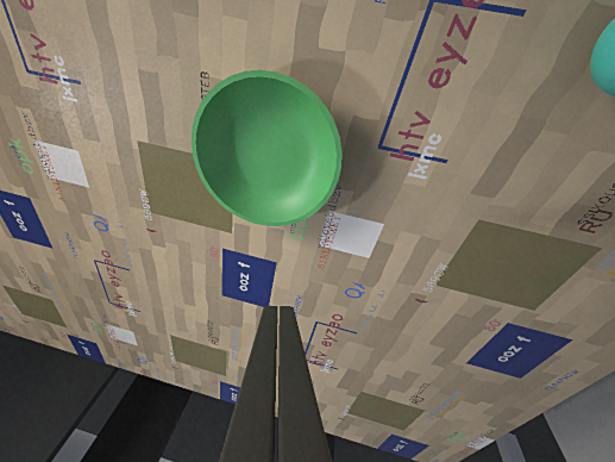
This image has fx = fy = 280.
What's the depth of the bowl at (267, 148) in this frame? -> Its depth is about 18 cm.
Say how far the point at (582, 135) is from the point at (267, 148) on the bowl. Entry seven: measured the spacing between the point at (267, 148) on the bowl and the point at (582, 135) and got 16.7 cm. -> It comes to 16.7 cm.
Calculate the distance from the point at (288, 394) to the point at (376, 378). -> Straight line: 27.1 cm.
